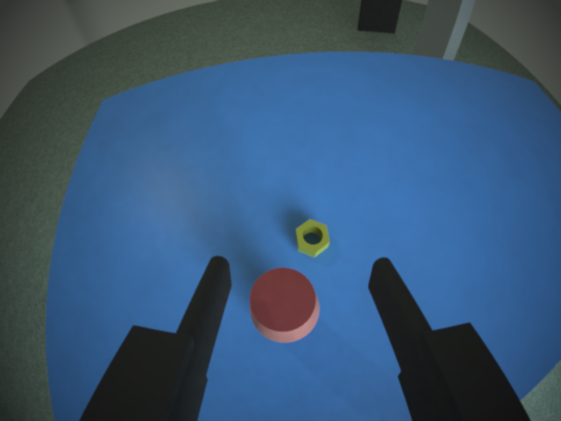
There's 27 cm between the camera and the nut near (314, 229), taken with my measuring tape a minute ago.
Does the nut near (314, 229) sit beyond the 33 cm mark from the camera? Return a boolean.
false
